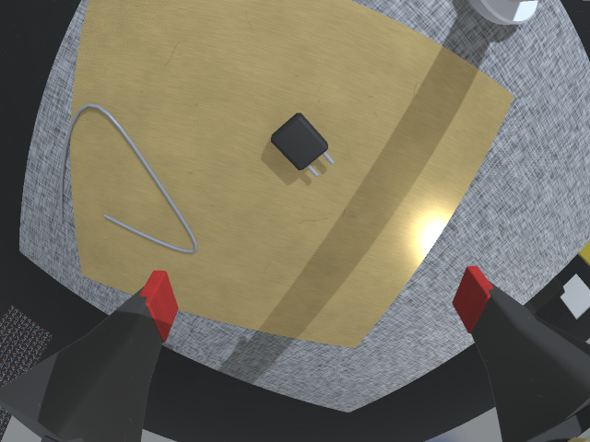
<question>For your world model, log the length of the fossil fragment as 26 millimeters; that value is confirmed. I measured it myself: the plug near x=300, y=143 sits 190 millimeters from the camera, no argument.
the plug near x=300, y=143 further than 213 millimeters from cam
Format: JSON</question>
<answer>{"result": false}</answer>
